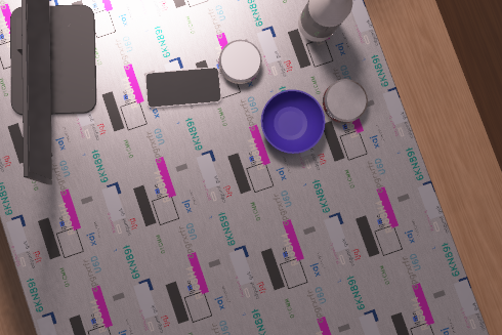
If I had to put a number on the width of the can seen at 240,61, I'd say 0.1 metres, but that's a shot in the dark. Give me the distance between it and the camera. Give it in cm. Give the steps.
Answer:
Real span ≈ 8.5 cm
Opposite edges: (218, 61), (261, 61)
Span in the image = 261 − 218 = 43 px
Focal length ≈ 980 px
Depth = focal length × real span ÷ span in the image = 980 × 8.5 ÷ 43 = 193.7 cm
